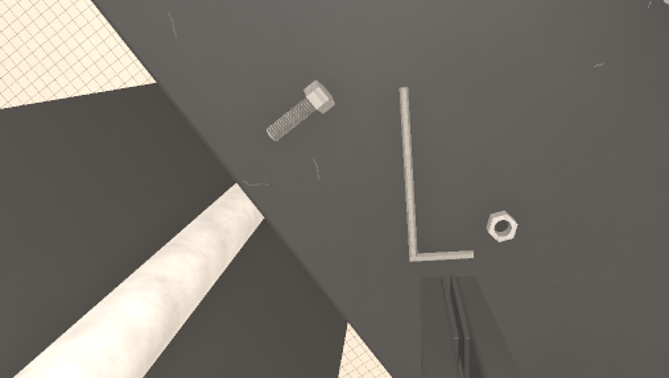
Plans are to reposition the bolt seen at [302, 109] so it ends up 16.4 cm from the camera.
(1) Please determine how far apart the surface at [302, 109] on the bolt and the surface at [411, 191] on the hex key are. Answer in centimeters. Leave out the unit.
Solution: 4.9
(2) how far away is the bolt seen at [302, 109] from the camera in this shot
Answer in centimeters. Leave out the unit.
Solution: 18.8
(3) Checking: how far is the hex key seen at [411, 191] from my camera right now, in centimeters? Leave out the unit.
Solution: 19.5
